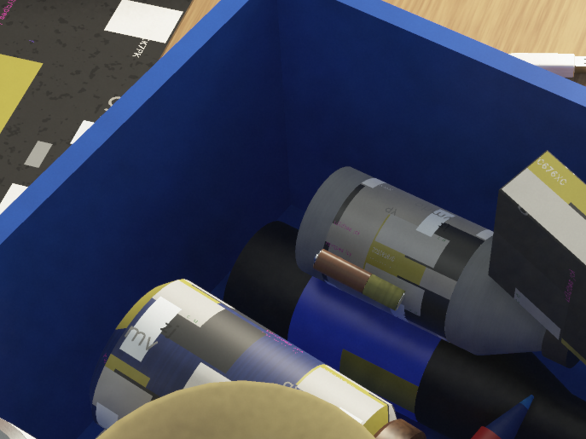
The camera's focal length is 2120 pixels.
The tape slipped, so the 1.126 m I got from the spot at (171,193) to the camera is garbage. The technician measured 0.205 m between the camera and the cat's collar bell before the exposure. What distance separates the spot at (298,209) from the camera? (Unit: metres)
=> roughly 1.163 m
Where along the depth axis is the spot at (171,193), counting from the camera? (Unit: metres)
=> roughly 1.044 m
